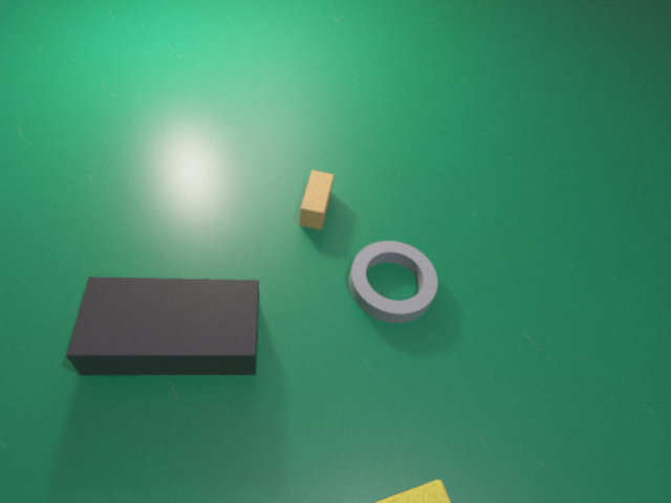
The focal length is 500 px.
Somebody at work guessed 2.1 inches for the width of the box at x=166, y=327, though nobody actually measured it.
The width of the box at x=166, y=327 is 4.2 inches.
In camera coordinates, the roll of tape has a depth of 24.5 inches.
